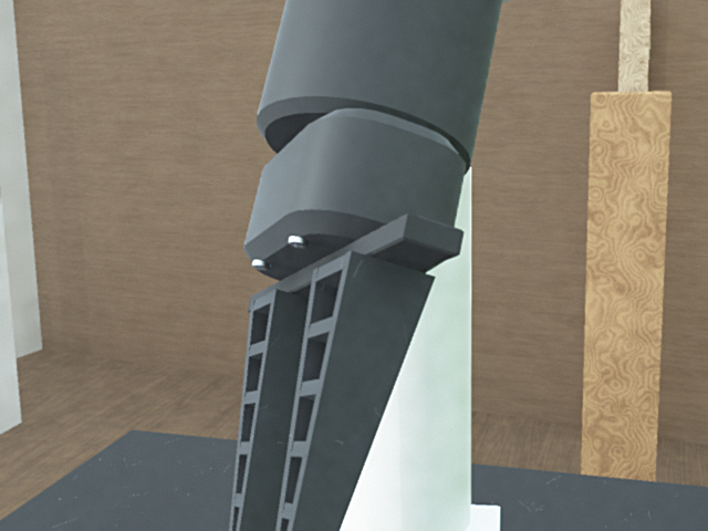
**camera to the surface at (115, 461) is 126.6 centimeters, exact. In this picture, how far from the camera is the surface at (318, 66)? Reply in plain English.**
It's 24.9 centimeters away.

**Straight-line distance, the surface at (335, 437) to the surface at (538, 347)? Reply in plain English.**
367.2 centimeters

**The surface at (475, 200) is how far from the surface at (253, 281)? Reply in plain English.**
I get 109.2 centimeters.

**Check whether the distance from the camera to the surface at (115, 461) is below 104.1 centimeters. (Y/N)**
N

